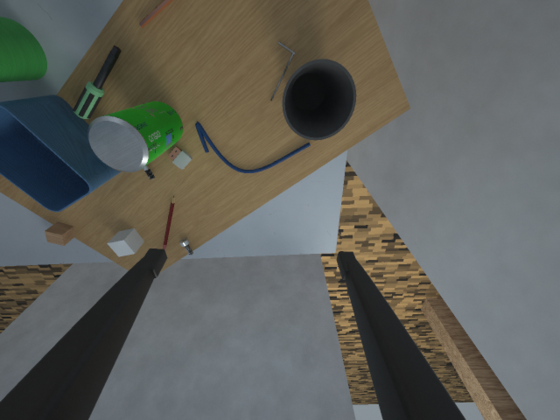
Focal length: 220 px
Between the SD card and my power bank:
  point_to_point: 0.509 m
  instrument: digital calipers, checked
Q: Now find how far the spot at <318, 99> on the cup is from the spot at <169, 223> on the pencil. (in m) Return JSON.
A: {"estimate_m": 0.368}
